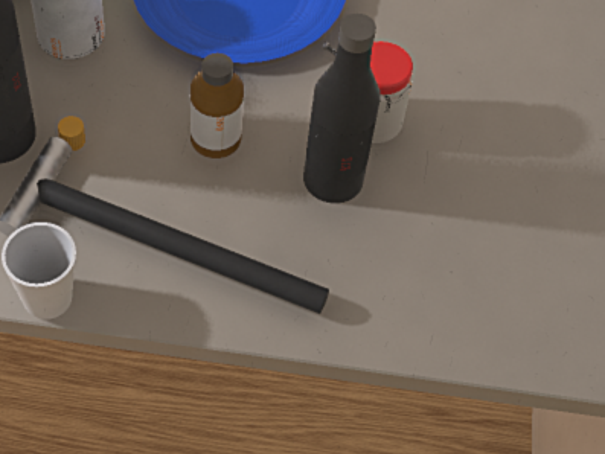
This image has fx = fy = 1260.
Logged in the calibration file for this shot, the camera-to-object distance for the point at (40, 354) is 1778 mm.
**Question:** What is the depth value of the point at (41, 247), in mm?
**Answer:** 1016 mm.

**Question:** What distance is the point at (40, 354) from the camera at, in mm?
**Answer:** 1778 mm.

